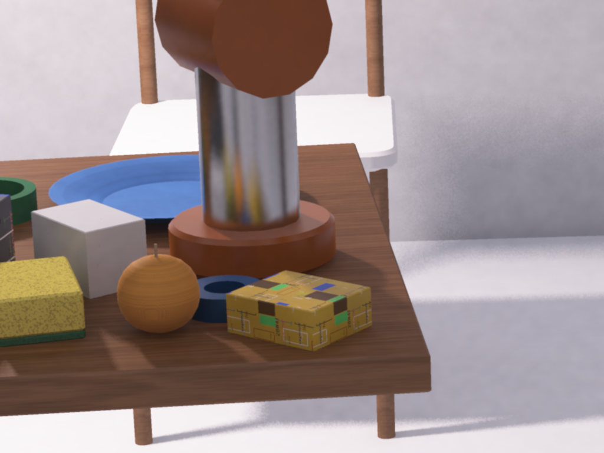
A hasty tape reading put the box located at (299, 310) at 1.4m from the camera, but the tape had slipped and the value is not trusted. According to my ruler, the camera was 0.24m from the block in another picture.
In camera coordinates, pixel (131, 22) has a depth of 4.31m.
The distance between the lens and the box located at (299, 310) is 1.57m.
